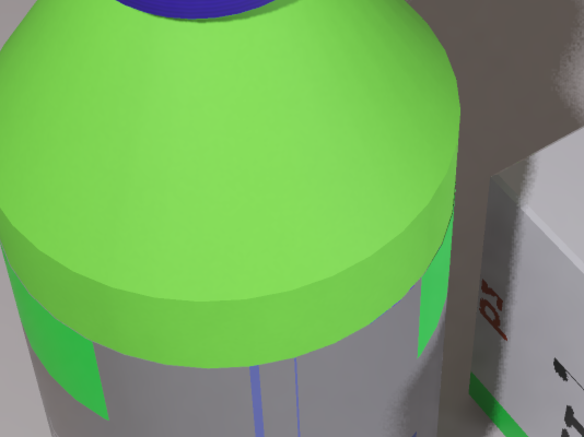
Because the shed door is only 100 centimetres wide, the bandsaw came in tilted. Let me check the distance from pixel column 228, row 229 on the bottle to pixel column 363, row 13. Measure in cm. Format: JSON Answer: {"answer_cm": 3.1}
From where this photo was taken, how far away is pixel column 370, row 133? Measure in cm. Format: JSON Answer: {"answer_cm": 20.5}
